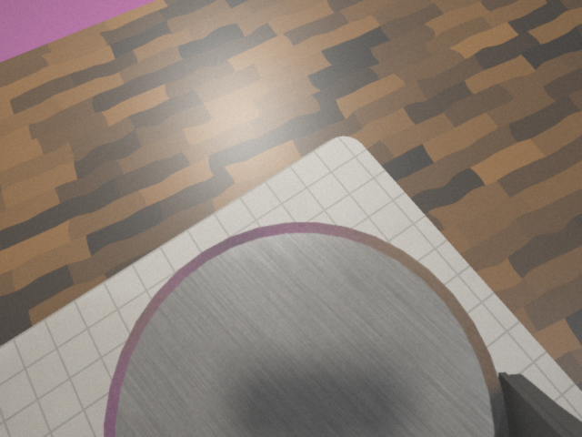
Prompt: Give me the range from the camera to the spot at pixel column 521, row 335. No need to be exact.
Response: 18 cm

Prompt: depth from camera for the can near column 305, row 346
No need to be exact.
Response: 8 cm

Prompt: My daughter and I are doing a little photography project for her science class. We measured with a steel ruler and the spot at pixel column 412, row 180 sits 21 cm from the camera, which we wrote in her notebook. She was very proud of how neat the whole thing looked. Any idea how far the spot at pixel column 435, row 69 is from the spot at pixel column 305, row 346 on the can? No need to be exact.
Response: 20 cm

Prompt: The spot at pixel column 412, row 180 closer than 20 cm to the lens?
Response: No

